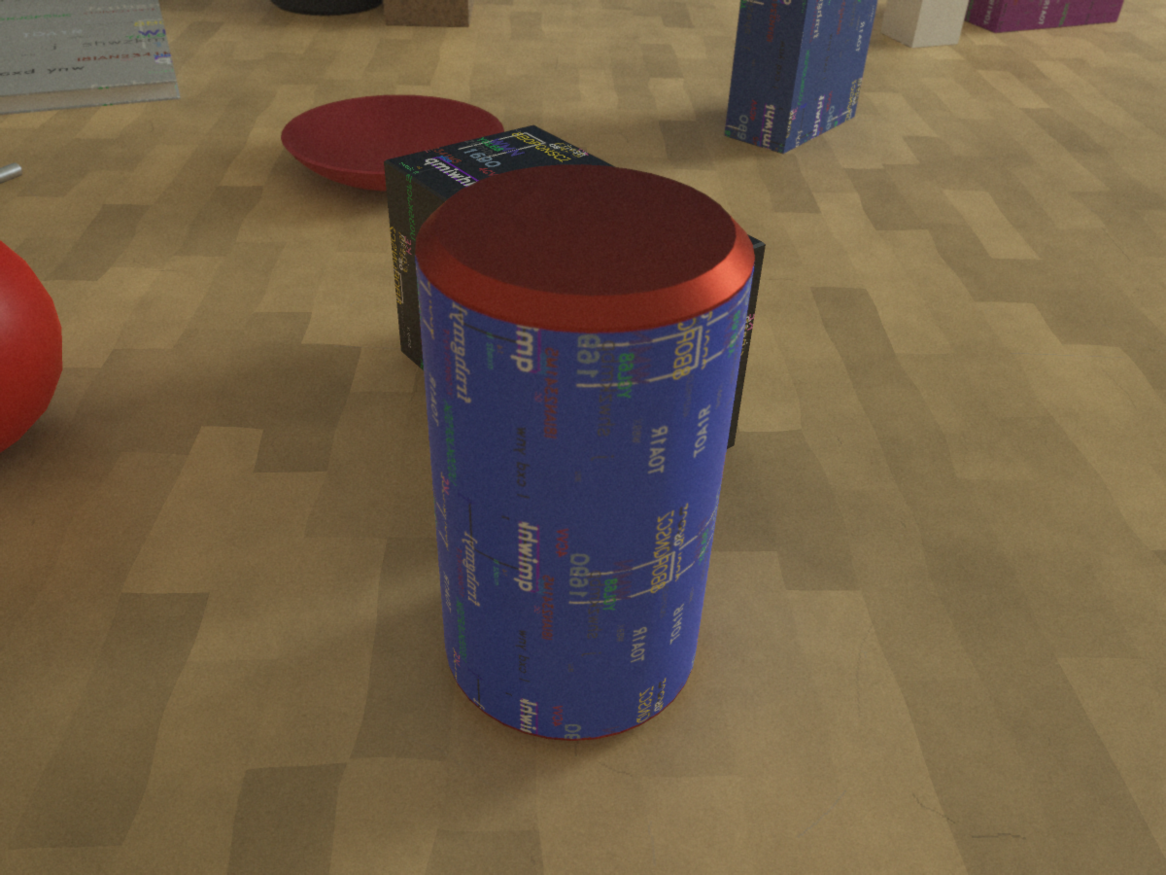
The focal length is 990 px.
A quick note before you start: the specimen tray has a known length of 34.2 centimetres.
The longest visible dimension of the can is 13.1 centimetres.
